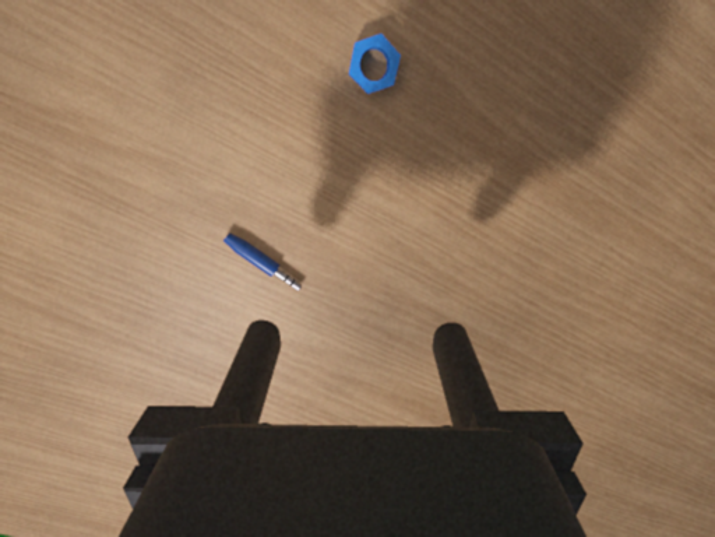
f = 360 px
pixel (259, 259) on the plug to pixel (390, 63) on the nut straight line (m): 0.091
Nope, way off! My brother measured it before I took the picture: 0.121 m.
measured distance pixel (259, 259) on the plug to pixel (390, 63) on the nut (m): 0.121
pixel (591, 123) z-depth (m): 0.191
